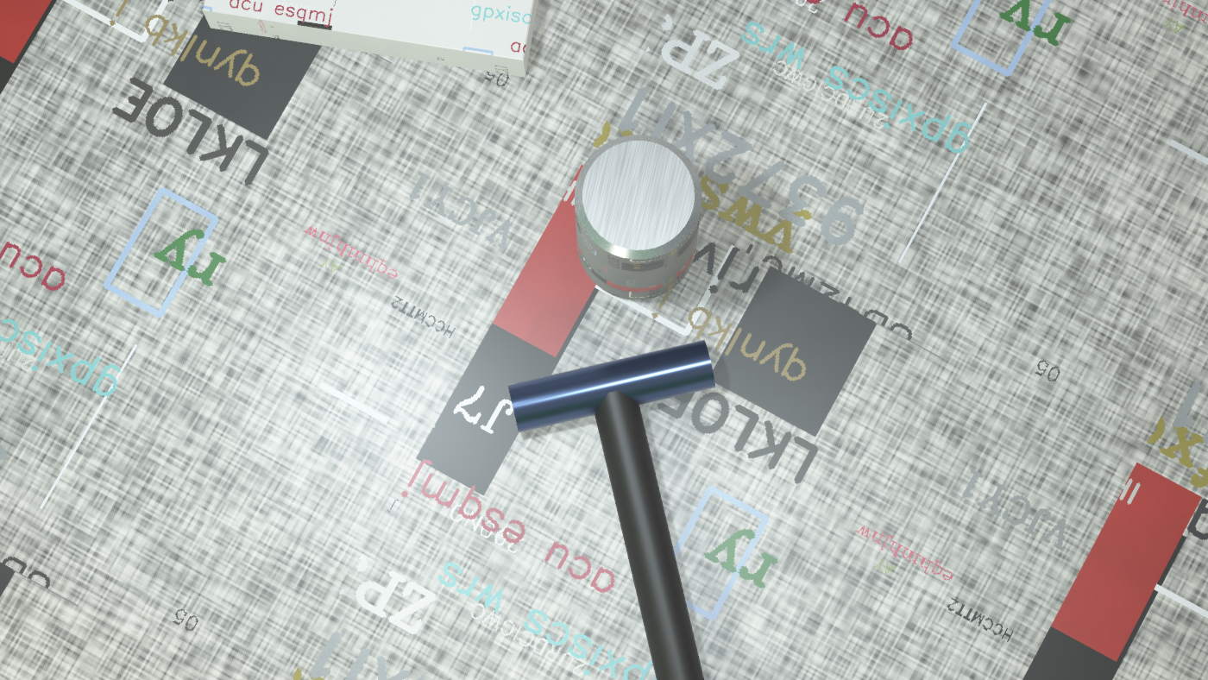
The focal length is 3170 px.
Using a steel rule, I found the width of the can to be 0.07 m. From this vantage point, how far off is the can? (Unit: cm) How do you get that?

Actual size = 7.0 cm (from the question)
Opposite edges: (575, 217), (699, 217)
Apparent size = 699 − 575 = 124 px
Distance from the camera = focal length × actual size / apparent size = 3170 × 7.0 / 124 = 179.0 cm
